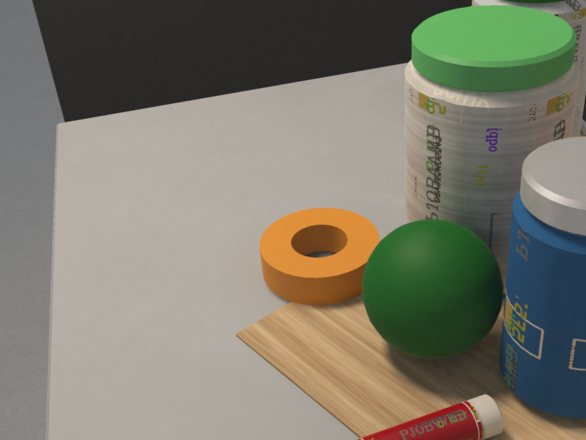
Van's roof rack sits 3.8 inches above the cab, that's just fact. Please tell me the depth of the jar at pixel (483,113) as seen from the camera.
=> 14.2 inches
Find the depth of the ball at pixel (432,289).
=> 13.8 inches
